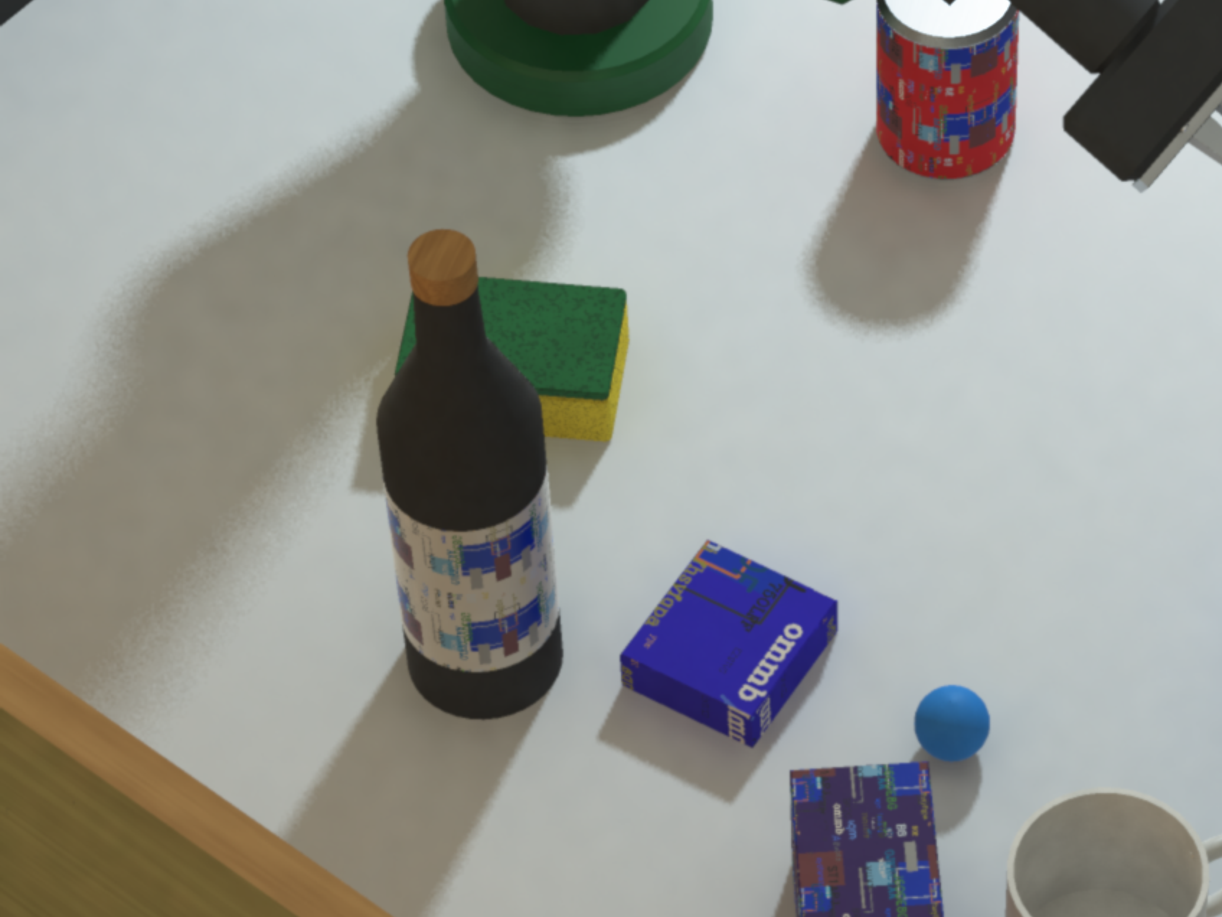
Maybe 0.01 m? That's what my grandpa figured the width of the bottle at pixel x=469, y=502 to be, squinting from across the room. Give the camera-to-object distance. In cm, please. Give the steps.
Real size ≈ 7.4 cm
Edge pixels: (384, 481), (546, 466)
Size in pixels = √((546 − 384)² + (481 − 466)²) = 163 px
Focal length ≈ 4870 px
Distance = focal length × real size ÷ size in pixels = 4870 × 7.4 ÷ 163 = 221.1 cm
